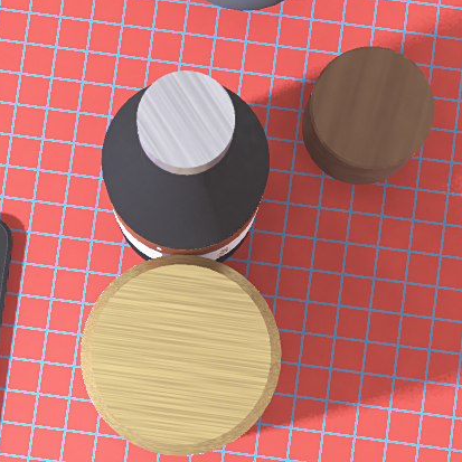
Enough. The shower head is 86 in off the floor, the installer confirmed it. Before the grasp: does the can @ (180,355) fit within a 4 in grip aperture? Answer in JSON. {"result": true}
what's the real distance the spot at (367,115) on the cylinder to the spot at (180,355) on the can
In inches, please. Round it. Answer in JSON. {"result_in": 5}
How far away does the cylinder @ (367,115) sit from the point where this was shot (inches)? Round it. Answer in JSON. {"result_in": 29}
